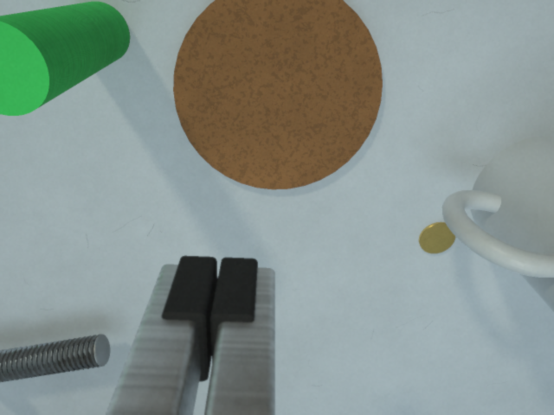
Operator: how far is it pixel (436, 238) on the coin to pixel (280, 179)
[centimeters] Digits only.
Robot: 10.3
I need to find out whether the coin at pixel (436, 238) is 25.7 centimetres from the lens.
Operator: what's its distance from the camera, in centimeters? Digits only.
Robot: 25.2
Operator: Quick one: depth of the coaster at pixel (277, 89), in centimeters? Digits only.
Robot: 20.4
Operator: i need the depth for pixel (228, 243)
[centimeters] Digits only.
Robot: 25
